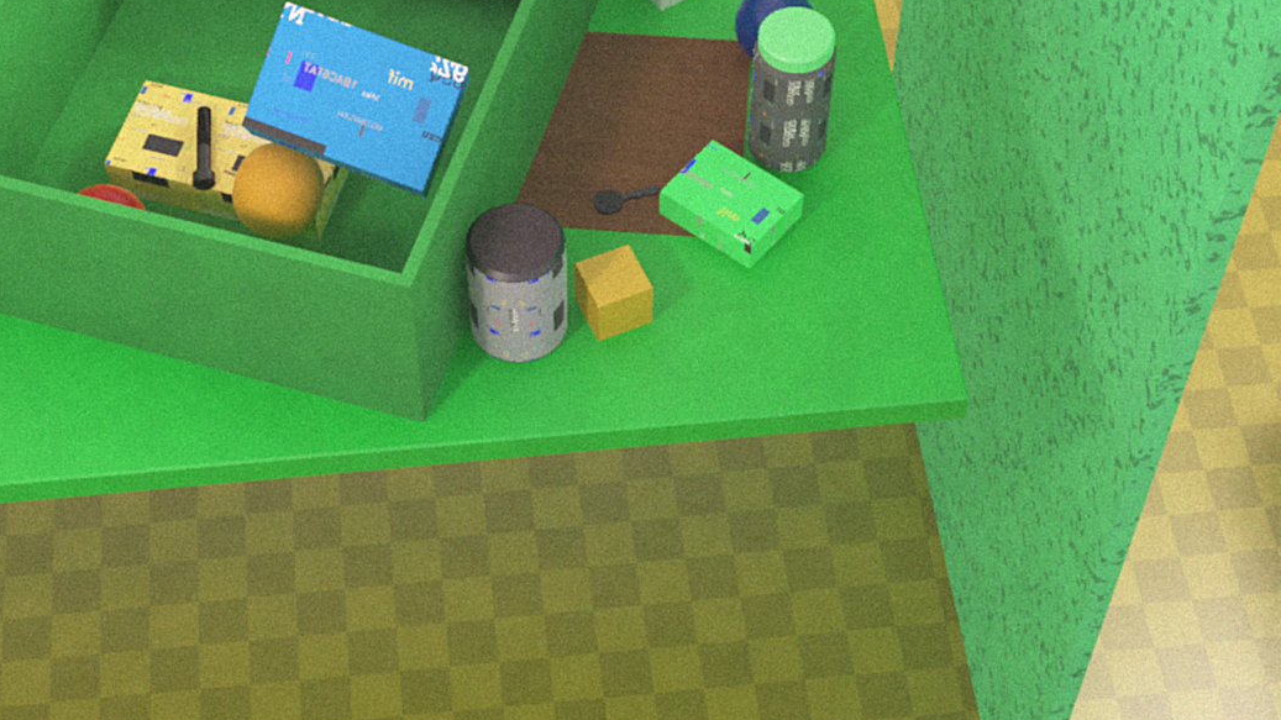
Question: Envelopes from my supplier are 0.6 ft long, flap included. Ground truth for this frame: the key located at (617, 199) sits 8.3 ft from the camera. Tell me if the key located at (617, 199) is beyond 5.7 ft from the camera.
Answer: yes

